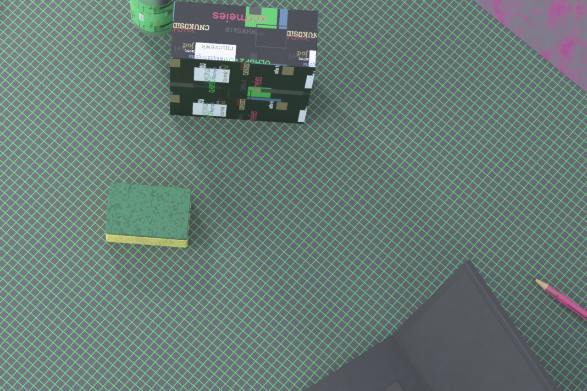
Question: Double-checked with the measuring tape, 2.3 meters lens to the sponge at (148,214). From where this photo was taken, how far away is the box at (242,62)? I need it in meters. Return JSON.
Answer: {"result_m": 2.18}

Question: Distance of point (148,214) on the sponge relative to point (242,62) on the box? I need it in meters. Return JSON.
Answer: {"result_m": 0.23}

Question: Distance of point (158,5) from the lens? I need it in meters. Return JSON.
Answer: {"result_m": 2.3}

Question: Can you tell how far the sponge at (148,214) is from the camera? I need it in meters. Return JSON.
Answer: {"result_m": 2.3}

